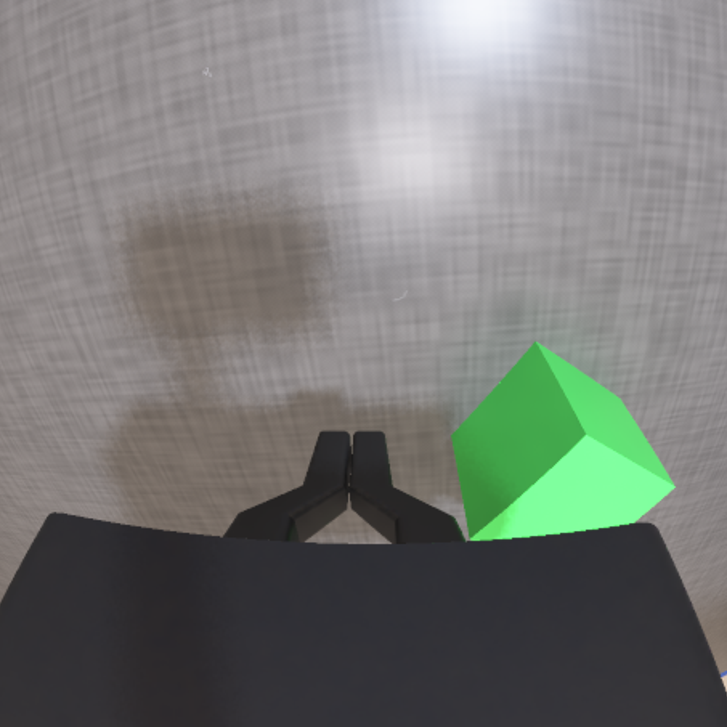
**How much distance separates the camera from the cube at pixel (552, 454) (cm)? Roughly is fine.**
The camera is 14 cm from the cube at pixel (552, 454).

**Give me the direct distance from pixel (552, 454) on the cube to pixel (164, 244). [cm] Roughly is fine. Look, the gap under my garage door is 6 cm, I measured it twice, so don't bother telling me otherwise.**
About 15 cm.

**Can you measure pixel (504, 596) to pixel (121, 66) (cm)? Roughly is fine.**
It comes to 18 cm.

